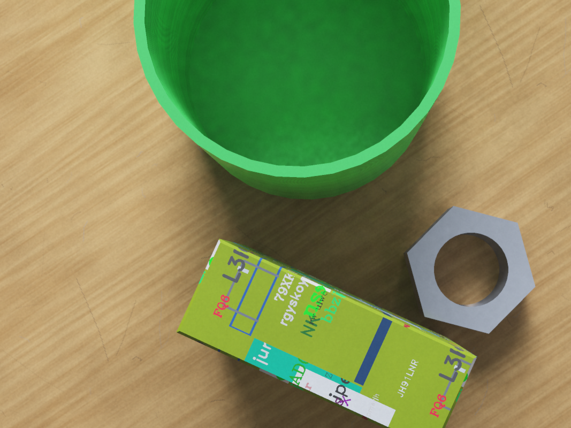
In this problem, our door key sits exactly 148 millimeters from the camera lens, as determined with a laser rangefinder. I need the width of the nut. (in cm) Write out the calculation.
Depth ~ 36.2 cm
Edges: (404, 252), (535, 286)
Size in the image = sqrt((535 - 404)**2 + (286 - 252)**2) = 135 px
Focal length ~ 1080 px
Actual size = depth * size in the image / focal length = 36.2 * 135 / 1080 = 4.5 cm
